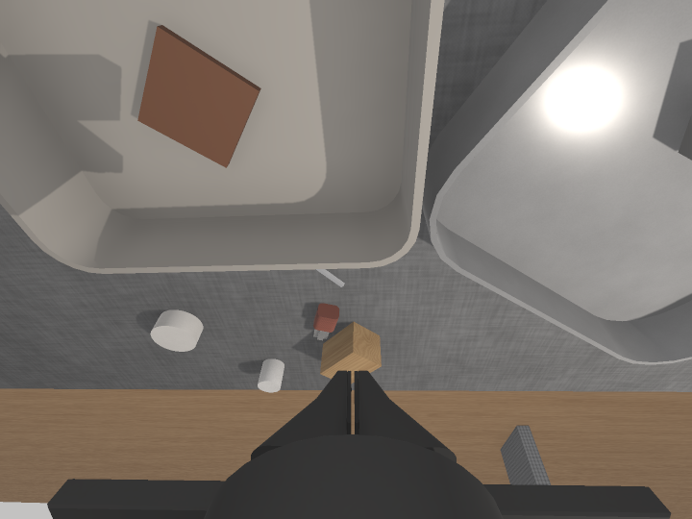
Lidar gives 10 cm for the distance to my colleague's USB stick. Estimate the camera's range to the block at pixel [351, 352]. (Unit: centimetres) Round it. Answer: 26 cm.
